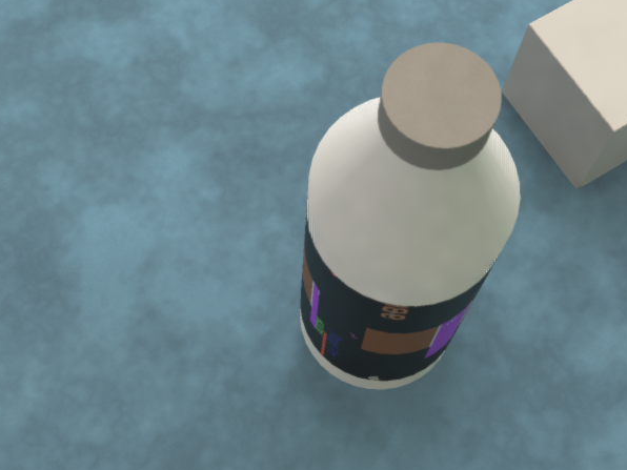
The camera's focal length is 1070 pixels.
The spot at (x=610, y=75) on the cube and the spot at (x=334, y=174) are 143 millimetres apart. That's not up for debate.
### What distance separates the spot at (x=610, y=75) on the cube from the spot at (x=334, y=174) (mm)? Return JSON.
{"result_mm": 143}

